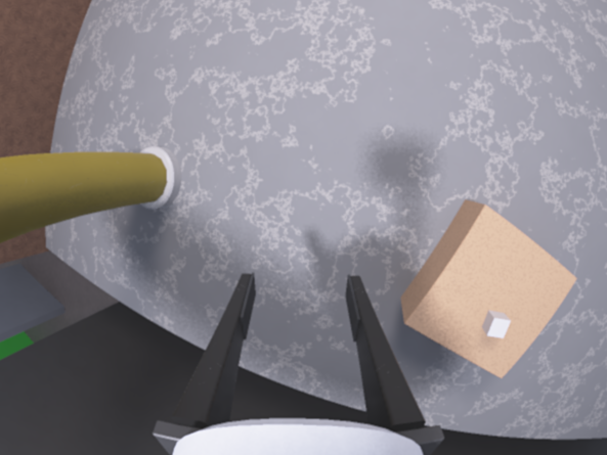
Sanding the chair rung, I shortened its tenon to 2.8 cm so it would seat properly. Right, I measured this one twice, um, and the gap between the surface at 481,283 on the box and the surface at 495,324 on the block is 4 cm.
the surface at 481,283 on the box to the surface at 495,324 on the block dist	4 cm.
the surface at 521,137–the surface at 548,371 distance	31.5 cm.
